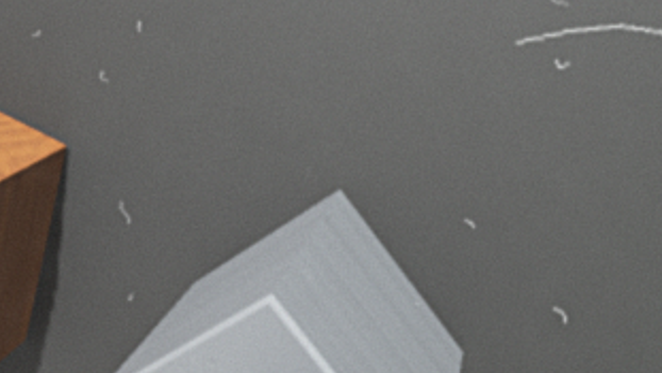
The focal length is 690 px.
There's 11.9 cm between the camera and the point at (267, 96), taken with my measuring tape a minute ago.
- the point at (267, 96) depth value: 11.9 cm
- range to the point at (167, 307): 14.2 cm
